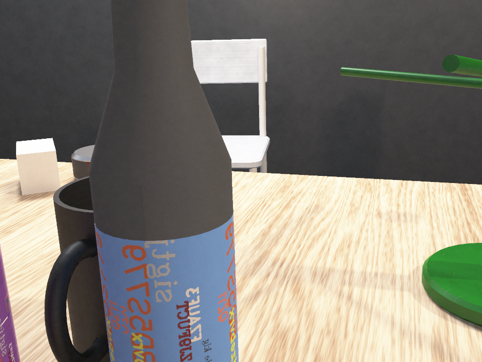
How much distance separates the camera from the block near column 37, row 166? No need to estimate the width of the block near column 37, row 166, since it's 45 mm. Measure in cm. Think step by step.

Real size ≈ 4.5 cm (given)
Edge pixels: (18, 168), (57, 163)
Size in pixels = √((57 − 18)² + (168 − 163)²) = 39 px
Focal length ≈ 540 px
Depth = focal length × real size ÷ size in pixels = 540 × 4.5 ÷ 39 = 62.3 cm
